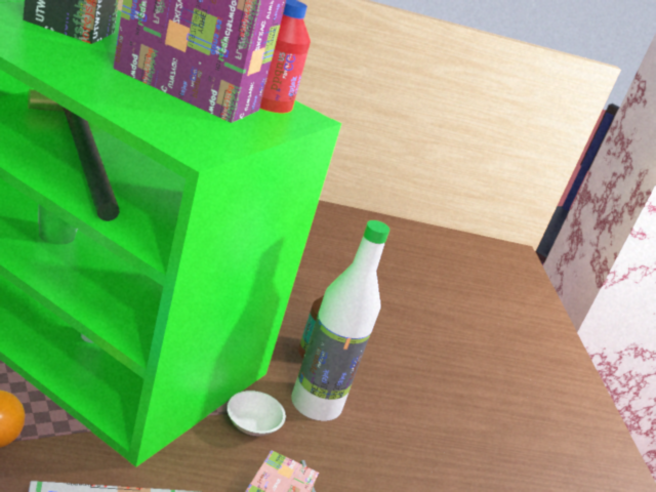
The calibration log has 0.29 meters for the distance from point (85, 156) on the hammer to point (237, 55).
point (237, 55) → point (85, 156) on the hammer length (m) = 0.29
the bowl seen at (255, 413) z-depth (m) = 1.332
